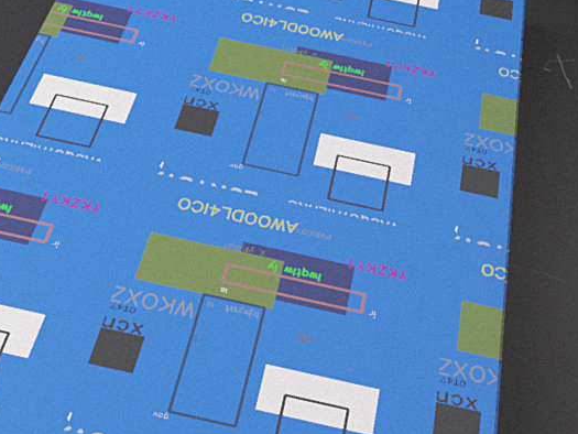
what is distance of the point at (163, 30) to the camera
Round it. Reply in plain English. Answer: Maybe 40 cm.
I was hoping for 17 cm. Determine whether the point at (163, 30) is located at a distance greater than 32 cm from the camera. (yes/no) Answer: yes
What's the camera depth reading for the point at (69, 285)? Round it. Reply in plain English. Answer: The point at (69, 285) sits about 32 cm away.
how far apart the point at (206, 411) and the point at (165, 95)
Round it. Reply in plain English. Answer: It's about 12 cm.
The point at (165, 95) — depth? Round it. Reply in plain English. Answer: 37 cm from the camera.
